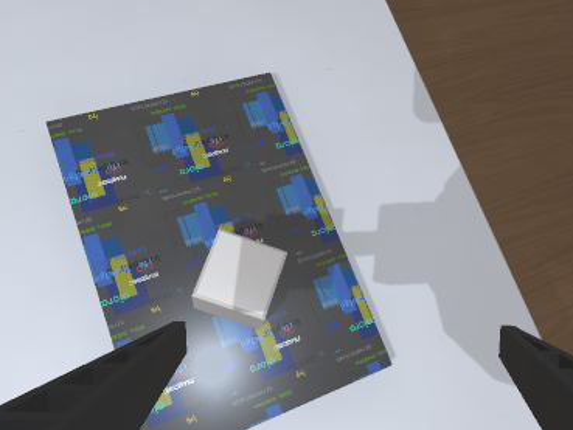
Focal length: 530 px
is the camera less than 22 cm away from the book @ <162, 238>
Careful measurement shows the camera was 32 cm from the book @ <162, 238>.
Nope

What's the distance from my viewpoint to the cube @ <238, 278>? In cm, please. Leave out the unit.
28

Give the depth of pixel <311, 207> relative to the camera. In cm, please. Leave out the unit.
34

